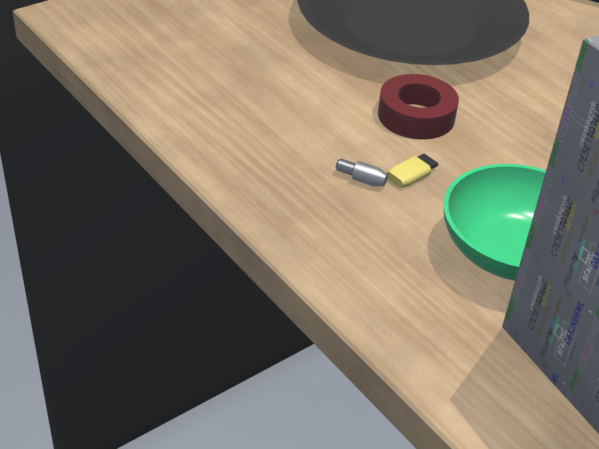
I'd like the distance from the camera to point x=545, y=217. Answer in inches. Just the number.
20.3
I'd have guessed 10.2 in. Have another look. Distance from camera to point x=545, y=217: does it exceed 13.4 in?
Yep
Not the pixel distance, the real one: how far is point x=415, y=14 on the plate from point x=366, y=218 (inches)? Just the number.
10.8
